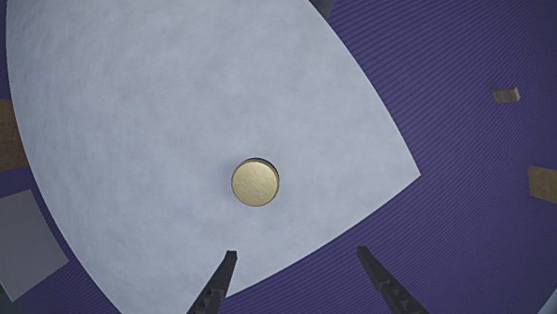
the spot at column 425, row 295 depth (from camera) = 44.9 in.
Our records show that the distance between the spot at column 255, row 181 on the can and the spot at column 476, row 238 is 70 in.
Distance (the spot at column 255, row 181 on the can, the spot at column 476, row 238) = 70 in.
